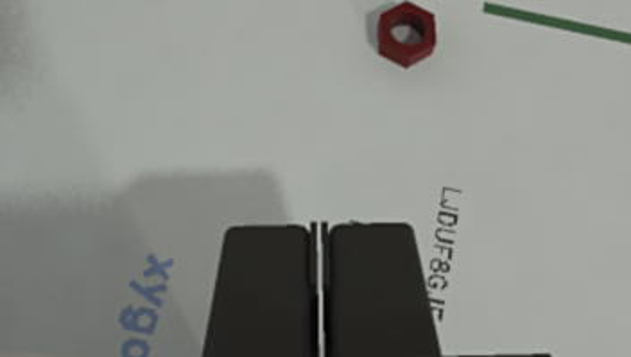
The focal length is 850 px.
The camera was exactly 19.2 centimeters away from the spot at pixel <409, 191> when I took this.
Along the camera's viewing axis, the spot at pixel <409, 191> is 19.2 centimeters out.
